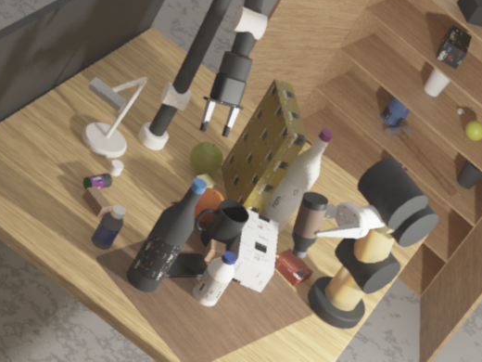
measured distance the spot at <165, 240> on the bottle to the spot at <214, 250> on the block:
0.26 metres
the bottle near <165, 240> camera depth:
2.92 metres
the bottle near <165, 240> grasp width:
0.07 metres
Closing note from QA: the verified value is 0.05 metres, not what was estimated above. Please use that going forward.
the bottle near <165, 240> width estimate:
0.05 metres
